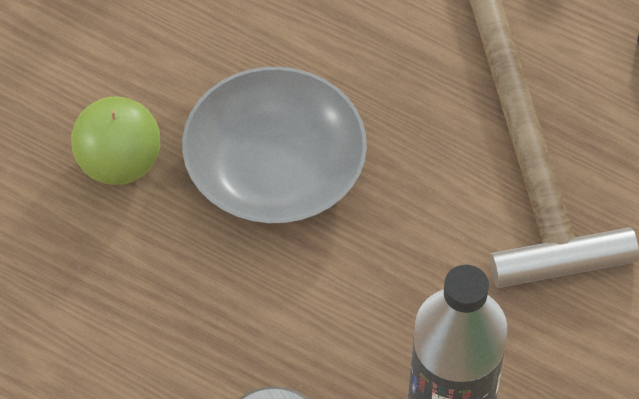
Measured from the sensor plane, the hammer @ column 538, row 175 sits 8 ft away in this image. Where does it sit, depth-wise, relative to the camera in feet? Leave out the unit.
8
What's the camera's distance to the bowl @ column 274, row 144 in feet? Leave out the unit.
8.1
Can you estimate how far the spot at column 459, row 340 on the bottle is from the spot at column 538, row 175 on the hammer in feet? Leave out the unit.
1.1
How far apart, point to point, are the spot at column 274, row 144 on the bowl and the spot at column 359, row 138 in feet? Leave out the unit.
0.3
